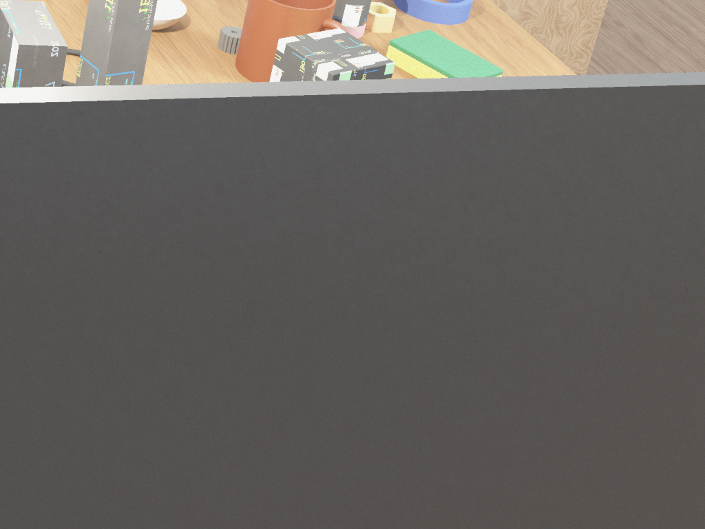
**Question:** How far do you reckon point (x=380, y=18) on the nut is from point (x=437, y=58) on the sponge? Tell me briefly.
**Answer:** 0.12 m or so.

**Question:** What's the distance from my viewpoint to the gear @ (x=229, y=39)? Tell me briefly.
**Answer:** Roughly 2.16 m.

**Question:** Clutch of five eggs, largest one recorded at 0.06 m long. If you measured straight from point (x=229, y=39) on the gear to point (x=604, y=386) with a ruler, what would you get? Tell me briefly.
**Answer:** Roughly 0.7 m in a straight line.

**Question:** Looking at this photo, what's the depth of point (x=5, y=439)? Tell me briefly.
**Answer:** The depth is 1.39 m.

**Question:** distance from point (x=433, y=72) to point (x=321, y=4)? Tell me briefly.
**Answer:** Just about 0.15 m.

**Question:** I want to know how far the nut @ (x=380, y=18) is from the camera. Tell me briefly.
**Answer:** Estimated at 2.29 m.

